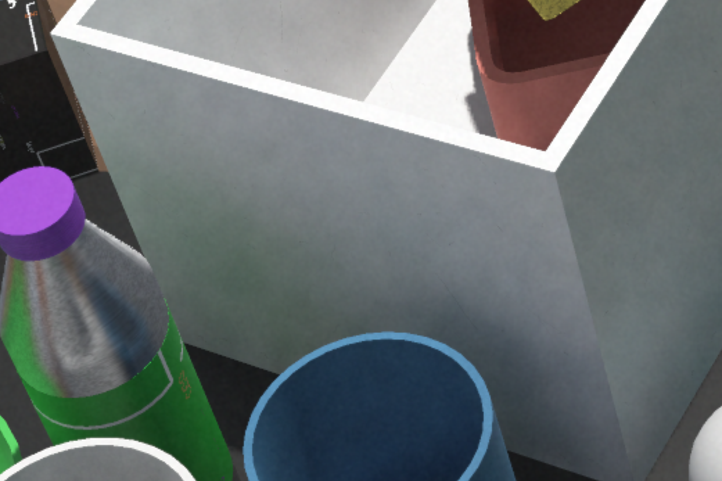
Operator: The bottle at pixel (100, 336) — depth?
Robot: 951 millimetres
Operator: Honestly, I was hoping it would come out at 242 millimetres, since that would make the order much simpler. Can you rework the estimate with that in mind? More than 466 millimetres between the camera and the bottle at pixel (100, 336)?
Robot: yep
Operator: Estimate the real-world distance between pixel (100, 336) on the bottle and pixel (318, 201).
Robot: 89 millimetres
